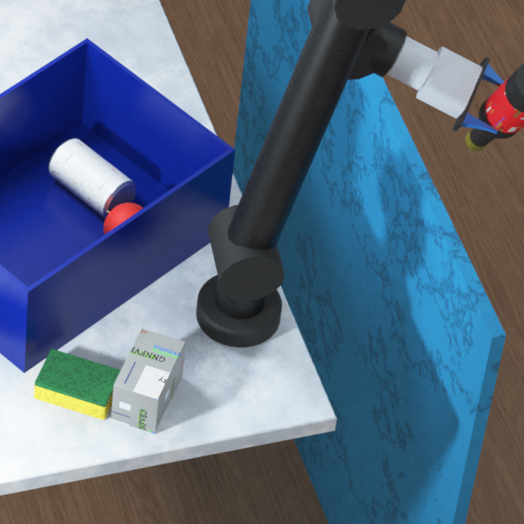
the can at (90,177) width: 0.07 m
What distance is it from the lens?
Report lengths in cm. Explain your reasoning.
Physical size = 7.0 cm (as stated)
Opposite edges: (78, 196), (106, 160)
Size in the image = √((106 - 78)² + (196 - 160)²) = 46 px
Focal length ≈ 3190 px
Depth = focal length × physical size / size in the image = 3190 × 7.0 / 46 = 485.4 cm
